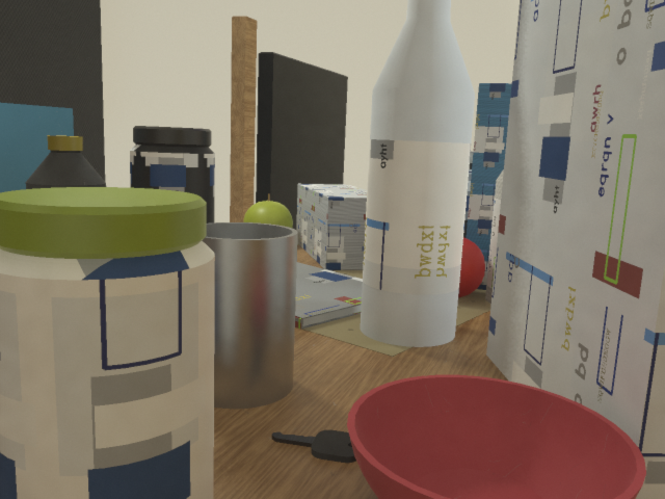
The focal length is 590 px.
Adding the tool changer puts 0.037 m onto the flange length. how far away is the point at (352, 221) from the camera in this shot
It's about 0.679 m away.
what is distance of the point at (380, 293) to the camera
0.443 m from the camera.
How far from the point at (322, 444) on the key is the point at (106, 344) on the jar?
About 0.149 m.
